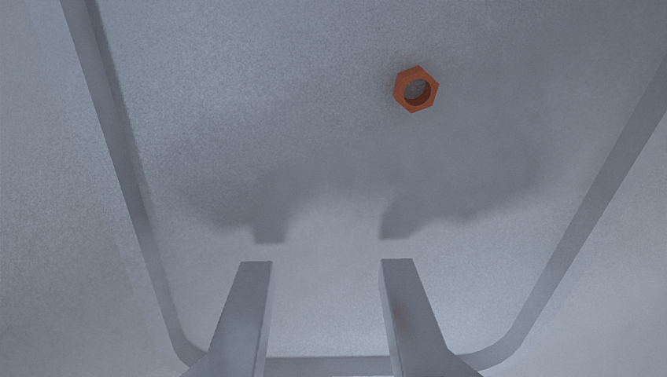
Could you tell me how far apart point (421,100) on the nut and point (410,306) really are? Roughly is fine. As the crow flies, point (421,100) on the nut to point (410,306) is 2 inches.
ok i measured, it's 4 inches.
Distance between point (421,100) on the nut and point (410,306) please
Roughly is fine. Going straight from point (421,100) on the nut to point (410,306) covers 4 inches.
